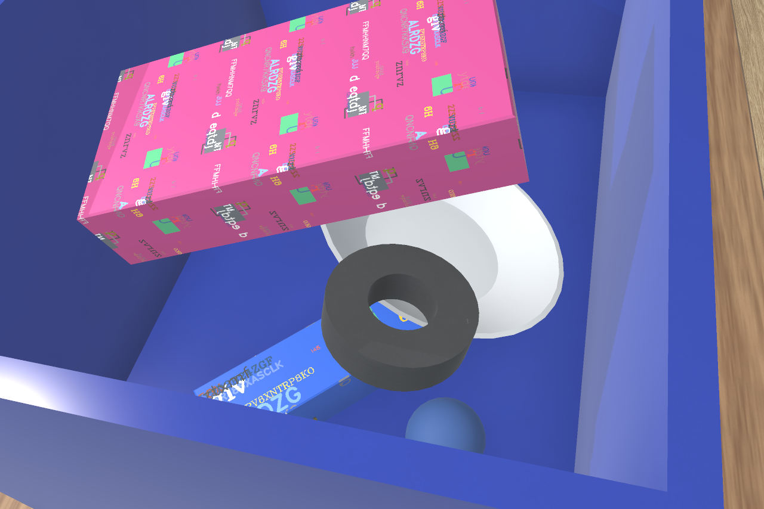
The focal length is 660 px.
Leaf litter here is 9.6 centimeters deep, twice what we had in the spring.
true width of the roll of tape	6.7 centimeters.
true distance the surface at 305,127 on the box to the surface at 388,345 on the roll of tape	9.7 centimeters.
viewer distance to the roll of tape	27.7 centimeters.
